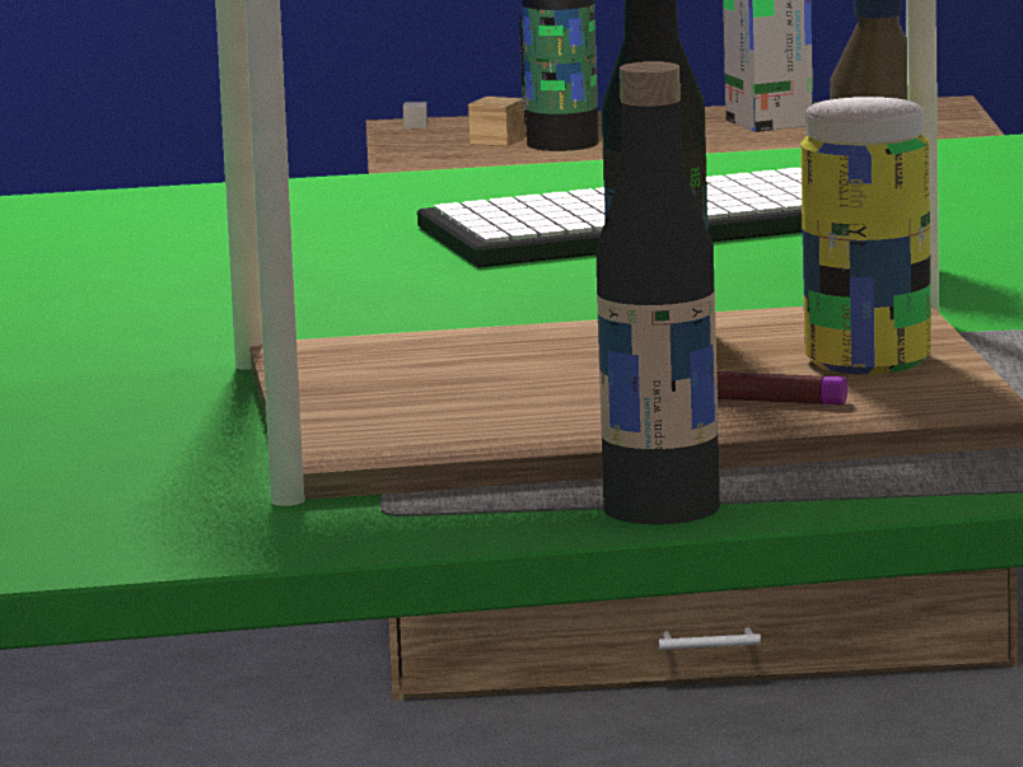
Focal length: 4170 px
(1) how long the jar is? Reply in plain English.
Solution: My estimate is 16 centimeters.
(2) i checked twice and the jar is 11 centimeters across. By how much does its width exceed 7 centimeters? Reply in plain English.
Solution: That would be 4 centimeters.
